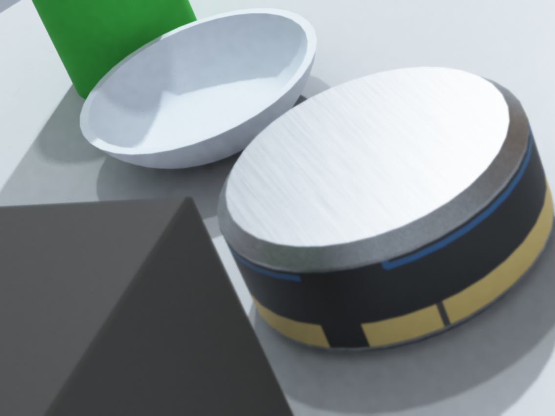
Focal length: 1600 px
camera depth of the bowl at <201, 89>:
54.1 cm
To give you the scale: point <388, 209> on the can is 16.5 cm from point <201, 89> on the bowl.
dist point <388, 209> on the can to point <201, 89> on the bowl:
16.5 cm
